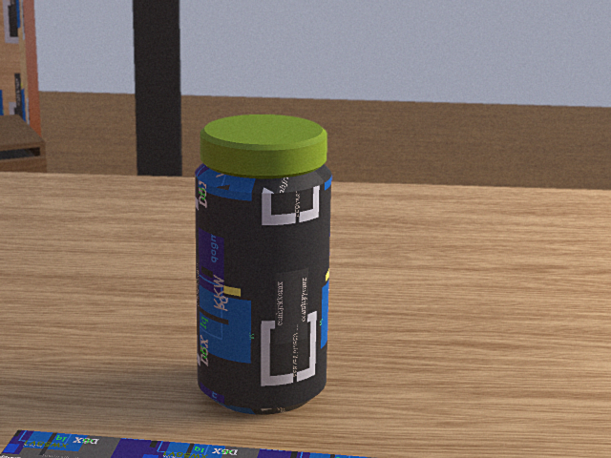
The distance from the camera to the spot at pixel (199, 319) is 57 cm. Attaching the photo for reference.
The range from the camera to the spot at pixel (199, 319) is 57 cm.
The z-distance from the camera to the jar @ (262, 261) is 54 cm.
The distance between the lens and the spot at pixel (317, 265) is 55.4 cm.
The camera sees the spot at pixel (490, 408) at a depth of 58 cm.
